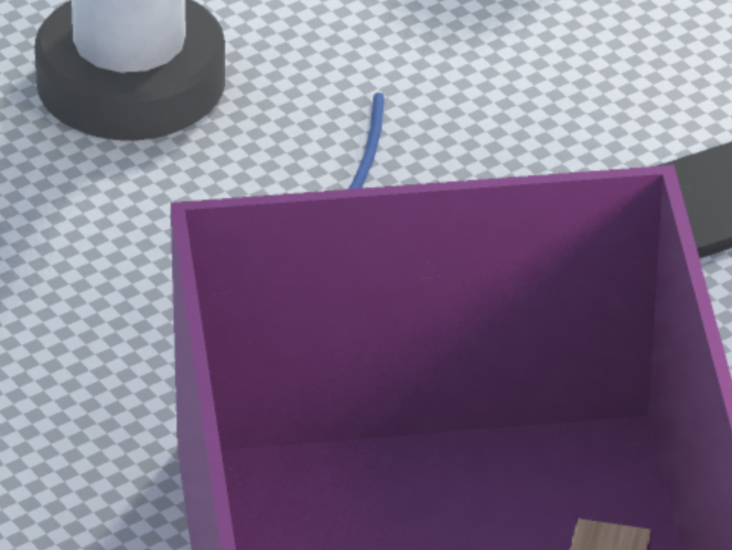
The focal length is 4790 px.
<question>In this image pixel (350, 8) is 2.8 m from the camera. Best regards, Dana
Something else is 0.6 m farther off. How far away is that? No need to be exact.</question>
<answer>That would be 3.4 m.</answer>
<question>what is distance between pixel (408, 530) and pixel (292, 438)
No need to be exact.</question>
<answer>Straight line: 0.1 m.</answer>
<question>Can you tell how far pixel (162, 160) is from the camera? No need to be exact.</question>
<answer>It's 2.7 m away.</answer>
